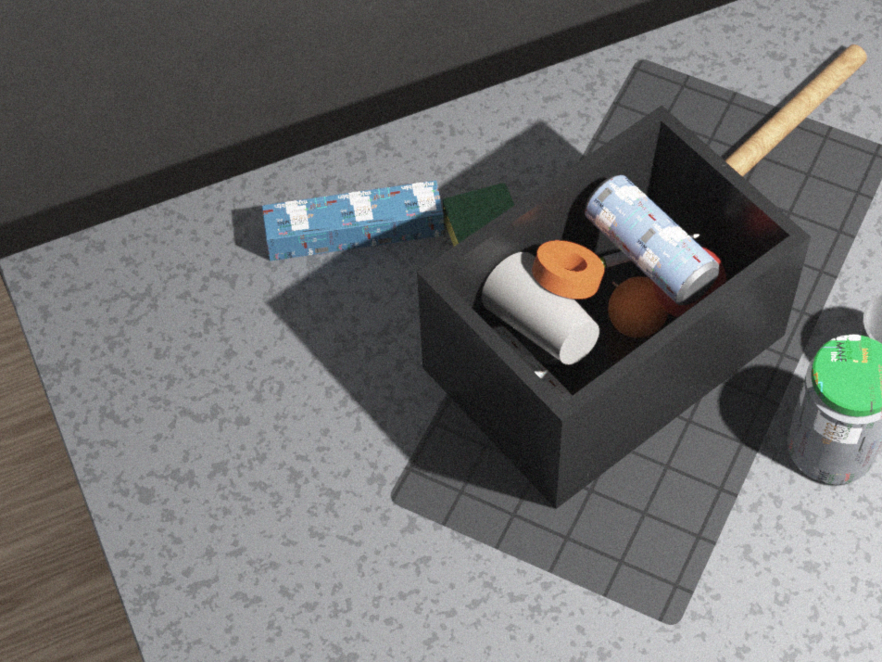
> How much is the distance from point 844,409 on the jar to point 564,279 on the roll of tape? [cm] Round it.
roughly 28 cm
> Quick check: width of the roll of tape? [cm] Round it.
roughly 6 cm
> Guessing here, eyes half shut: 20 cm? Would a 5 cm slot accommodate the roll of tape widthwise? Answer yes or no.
no
